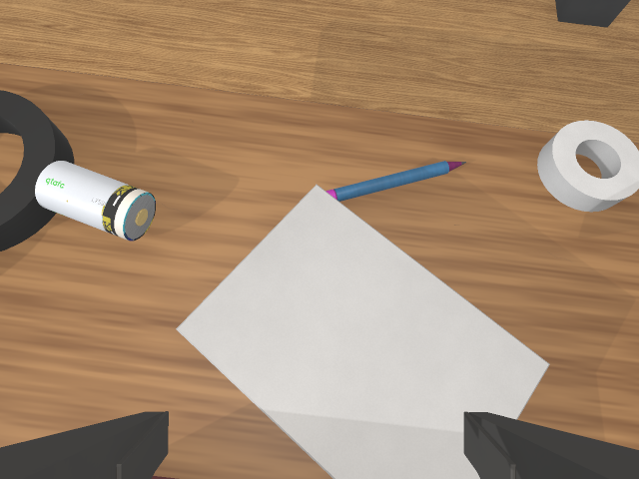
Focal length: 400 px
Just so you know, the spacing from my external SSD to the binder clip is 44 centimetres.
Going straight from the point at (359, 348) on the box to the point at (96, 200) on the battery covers 17.7 centimetres.
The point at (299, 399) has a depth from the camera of 18.9 centimetres.
